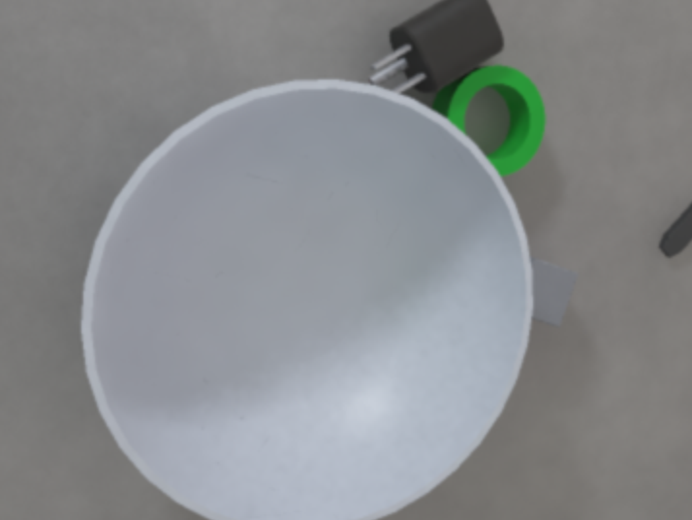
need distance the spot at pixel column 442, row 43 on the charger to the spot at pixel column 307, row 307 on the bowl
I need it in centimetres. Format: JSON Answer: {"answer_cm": 12.3}
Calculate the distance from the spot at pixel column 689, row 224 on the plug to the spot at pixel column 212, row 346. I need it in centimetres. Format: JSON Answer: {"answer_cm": 24.2}
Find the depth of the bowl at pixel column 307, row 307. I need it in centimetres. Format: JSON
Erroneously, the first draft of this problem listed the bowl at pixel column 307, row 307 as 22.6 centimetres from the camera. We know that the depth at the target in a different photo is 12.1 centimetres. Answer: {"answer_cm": 37}
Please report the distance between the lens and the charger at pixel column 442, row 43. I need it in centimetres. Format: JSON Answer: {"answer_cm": 34.4}
